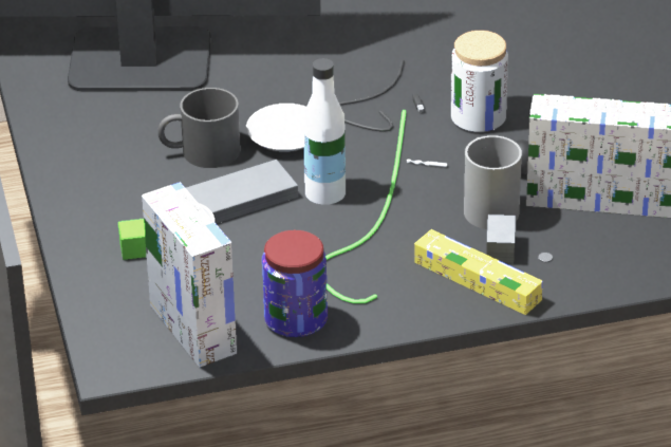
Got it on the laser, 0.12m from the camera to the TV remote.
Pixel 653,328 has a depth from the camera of 4.79m.
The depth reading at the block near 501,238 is 3.69m.
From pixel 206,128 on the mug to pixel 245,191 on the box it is 0.12m.
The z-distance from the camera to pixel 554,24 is 4.18m.
